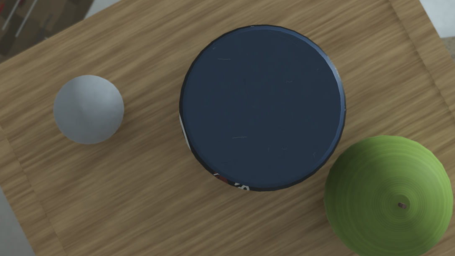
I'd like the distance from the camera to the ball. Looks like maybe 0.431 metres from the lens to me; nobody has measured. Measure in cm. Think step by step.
Actual size ≈ 4.2 cm
Opposite edges: (53, 109), (123, 109)
Apparent size = 123 - 53 = 70 px
Focal length ≈ 710 px
Depth = focal length * actual size / apparent size = 710 * 4.2 / 70 = 42.6 cm
